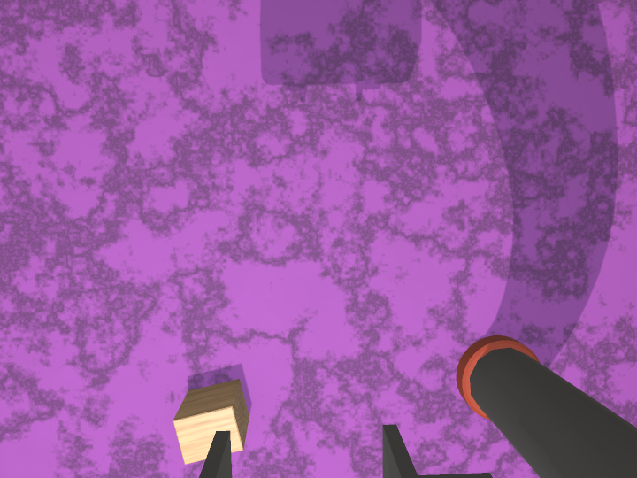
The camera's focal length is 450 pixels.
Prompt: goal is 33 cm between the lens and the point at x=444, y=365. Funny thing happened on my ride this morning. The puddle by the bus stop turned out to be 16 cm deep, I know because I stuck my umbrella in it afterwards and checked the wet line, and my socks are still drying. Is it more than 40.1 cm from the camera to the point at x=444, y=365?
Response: Yes

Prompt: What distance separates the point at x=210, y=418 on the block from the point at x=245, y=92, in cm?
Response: 31.7 cm

